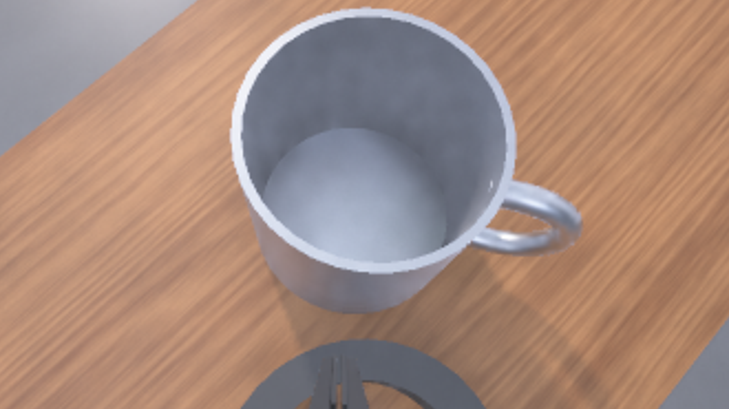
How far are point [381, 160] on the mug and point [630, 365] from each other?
141 mm
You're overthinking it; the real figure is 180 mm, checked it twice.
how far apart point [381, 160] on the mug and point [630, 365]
180 mm
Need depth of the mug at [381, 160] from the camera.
329 mm
